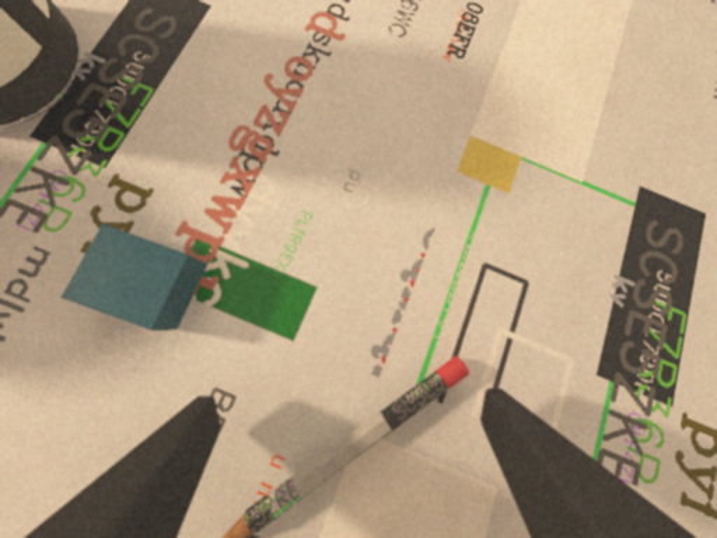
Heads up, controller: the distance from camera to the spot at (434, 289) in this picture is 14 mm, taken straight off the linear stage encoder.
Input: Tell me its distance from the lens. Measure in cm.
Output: That 14 mm doesn't fit this picture. I'd estimate 14 cm.
